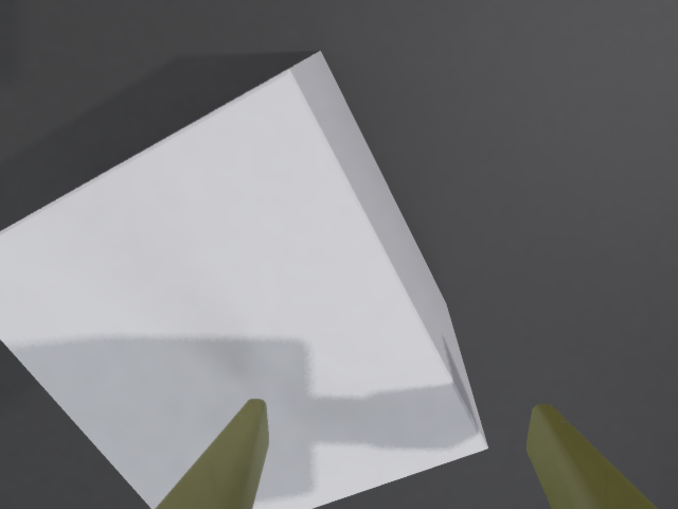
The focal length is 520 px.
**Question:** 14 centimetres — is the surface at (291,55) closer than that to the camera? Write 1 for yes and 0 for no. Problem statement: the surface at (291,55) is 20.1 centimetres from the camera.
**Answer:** 0

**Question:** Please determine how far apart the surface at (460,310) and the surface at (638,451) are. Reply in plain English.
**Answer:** The direct distance between the surface at (460,310) and the surface at (638,451) works out to 12.9 centimetres.

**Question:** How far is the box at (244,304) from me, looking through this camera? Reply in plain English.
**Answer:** Relative to the camera, the box at (244,304) sits at a depth of 14.1 centimetres.

